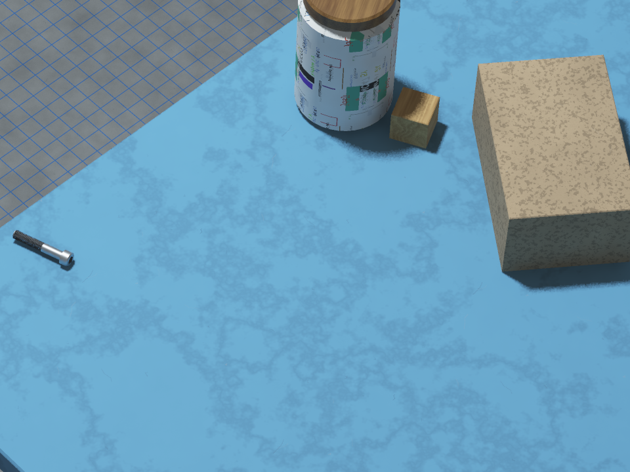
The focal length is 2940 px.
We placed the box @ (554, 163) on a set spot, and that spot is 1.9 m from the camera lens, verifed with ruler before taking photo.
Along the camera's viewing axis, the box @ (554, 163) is 1.9 m out.
